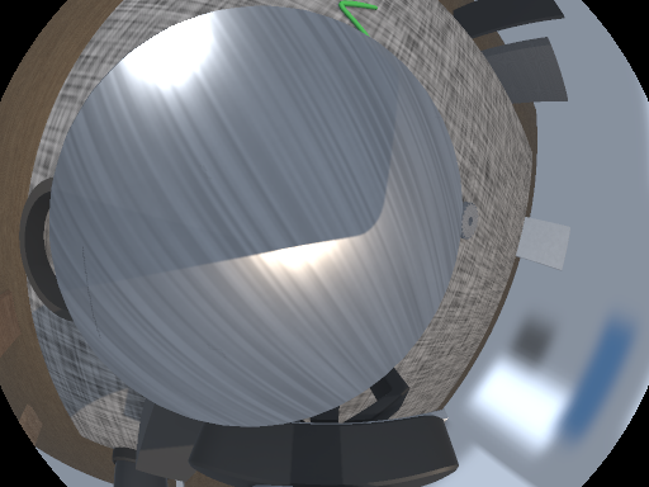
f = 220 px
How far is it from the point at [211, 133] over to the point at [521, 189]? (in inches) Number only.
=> 22.1
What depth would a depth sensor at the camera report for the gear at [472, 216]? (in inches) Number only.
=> 9
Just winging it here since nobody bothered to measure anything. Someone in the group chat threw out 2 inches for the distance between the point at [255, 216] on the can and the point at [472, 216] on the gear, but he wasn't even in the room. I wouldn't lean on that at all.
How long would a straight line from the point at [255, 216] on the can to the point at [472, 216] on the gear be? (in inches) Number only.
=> 11.1
